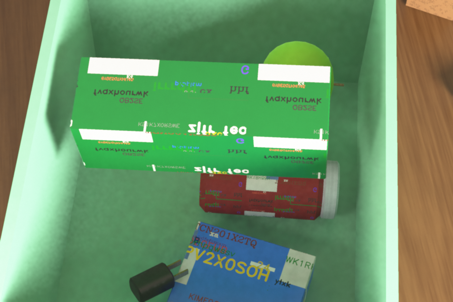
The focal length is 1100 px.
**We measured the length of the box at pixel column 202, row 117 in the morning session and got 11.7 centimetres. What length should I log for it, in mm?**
117 millimeters.

